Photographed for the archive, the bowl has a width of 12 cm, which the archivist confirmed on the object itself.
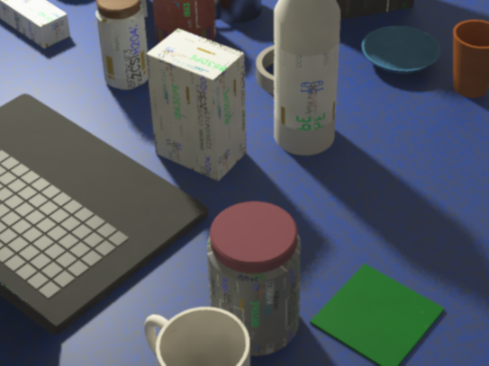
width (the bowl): 12 cm
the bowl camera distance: 153 cm
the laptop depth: 123 cm
